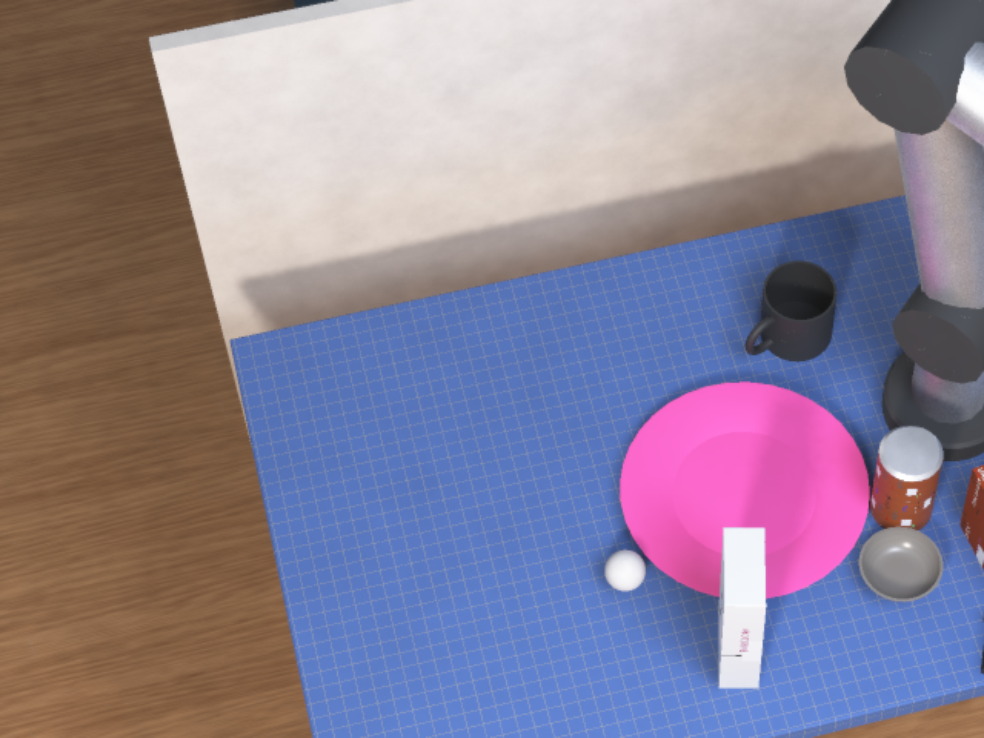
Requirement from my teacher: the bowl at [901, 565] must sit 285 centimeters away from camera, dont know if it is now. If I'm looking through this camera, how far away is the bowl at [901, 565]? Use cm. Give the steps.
Physical size ~ 8.5 cm
Edge pixels: (860, 565), (941, 565)
Size in pixels = 941 - 860 = 81 px
Focal length ~ 2550 px
Distance from the camera = focal length * physical size / size in pixels = 2550 * 8.5 / 81 = 267.6 cm
